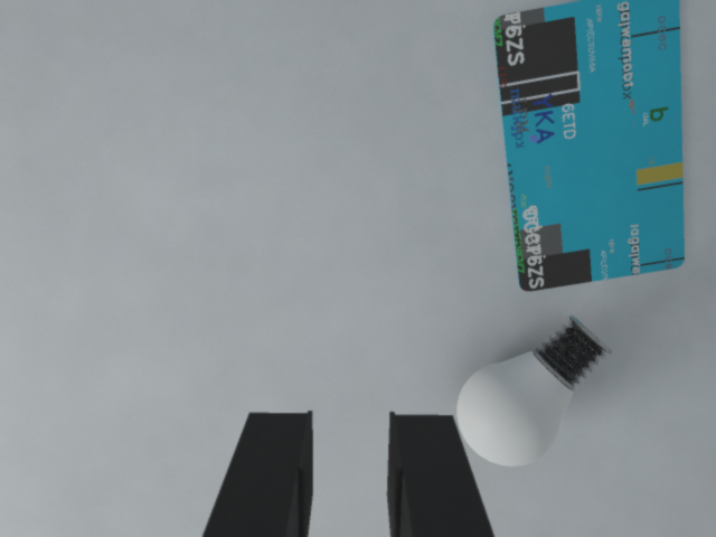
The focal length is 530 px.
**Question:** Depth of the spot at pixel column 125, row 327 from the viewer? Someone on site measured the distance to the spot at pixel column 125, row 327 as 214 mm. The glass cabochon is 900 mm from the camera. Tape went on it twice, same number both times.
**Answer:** The camera is 214 mm from the spot at pixel column 125, row 327.

